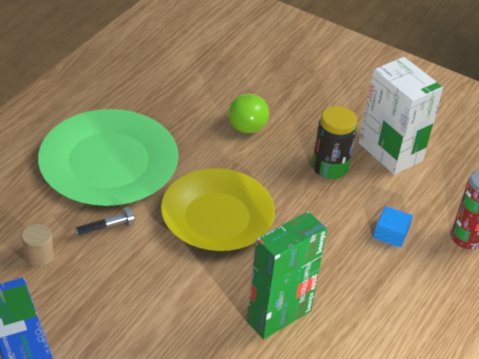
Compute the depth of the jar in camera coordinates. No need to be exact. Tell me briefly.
I'd estimate 161 centimetres.
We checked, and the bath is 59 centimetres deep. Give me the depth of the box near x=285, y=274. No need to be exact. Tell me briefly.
The box near x=285, y=274 sits about 135 centimetres away.
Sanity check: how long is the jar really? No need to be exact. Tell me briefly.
About 13 centimetres, I think.
